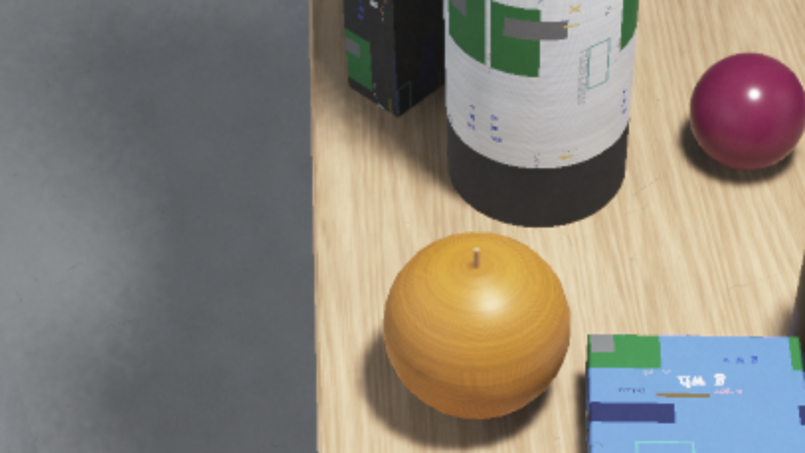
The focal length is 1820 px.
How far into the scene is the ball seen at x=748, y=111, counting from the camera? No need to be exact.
85 centimetres.
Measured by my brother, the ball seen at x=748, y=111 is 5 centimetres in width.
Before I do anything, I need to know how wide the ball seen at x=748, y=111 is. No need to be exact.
5 centimetres.
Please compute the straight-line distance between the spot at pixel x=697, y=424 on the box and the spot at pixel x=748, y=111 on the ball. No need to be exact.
16 centimetres.
